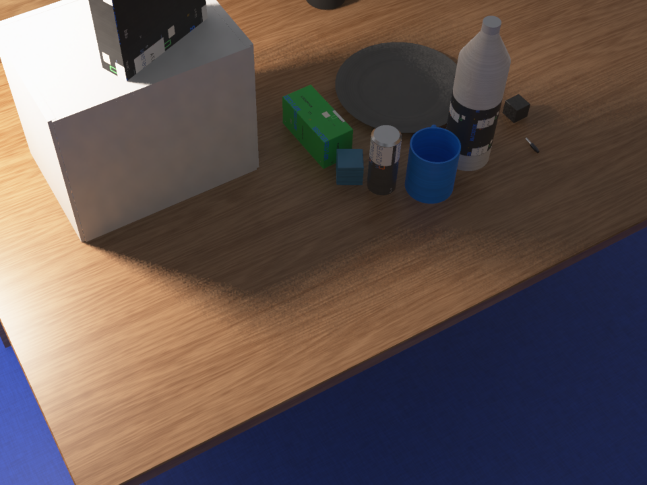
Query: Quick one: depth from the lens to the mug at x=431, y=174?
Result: Around 1.67 meters.
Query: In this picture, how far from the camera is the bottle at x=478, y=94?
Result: The bottle at x=478, y=94 sits about 1.63 meters away.
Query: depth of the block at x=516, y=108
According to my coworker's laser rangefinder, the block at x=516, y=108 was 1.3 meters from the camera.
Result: According to the information above, 1.3 meters.
